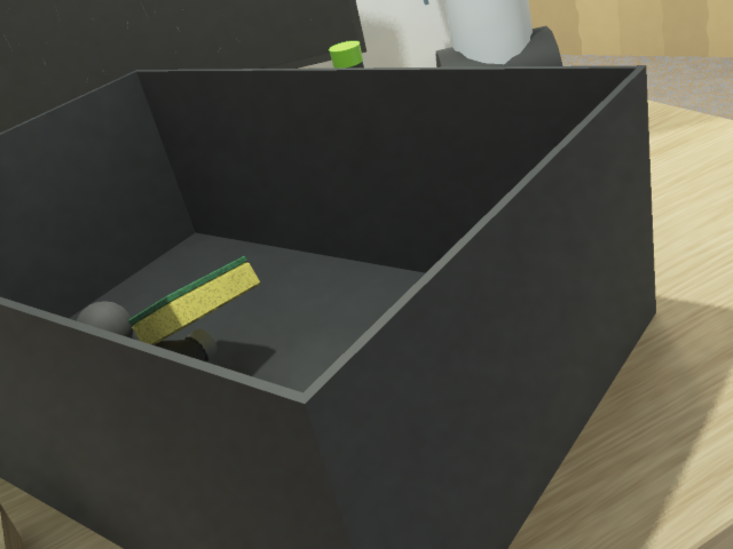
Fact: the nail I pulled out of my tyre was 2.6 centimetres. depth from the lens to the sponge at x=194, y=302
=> Along the camera's viewing axis, the sponge at x=194, y=302 is 66.5 centimetres out.
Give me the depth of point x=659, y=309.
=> Measured from the camera, point x=659, y=309 is 69.3 centimetres away.
